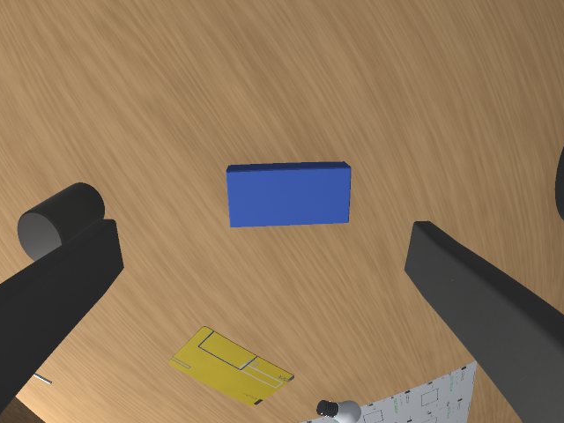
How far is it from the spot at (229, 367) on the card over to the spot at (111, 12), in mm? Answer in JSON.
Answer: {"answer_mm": 251}
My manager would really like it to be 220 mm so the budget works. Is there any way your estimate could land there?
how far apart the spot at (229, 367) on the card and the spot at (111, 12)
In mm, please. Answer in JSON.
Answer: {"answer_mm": 251}
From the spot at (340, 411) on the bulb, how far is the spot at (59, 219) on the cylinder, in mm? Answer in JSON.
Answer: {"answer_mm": 247}
